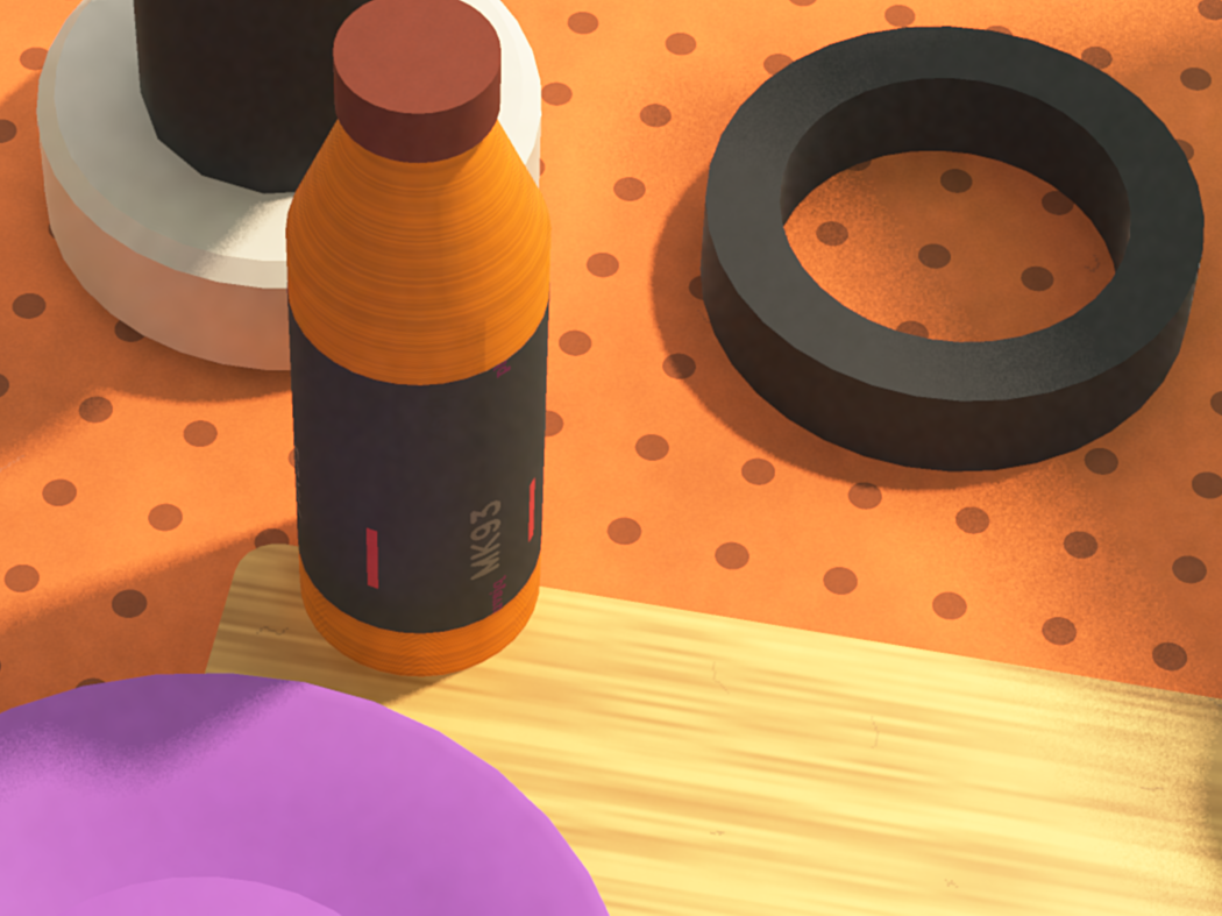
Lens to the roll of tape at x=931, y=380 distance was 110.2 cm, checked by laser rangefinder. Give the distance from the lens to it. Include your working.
Depth ~ 110.2 cm, as given
No estimate is needed, so the answer is 110.2 cm.
